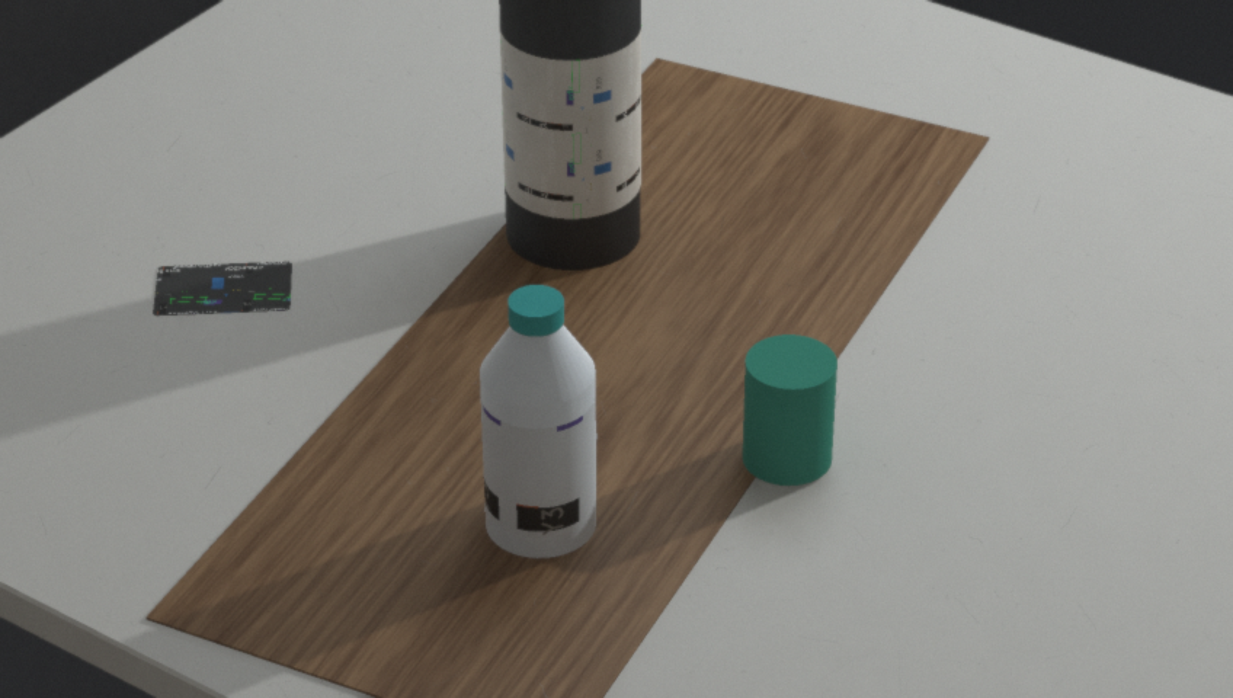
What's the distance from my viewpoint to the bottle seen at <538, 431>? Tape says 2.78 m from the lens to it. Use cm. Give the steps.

Distance = 278.0 cm (from the question)
There's nothing to calculate: the depth is 278.0 cm.
